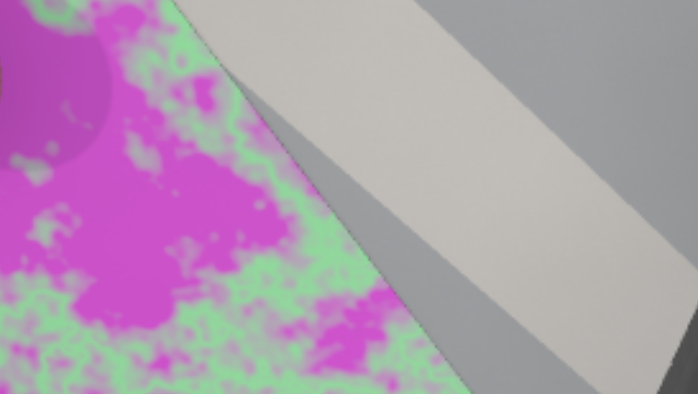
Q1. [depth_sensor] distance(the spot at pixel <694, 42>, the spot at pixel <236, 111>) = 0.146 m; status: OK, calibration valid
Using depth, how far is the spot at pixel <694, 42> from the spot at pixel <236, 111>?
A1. 0.146 m

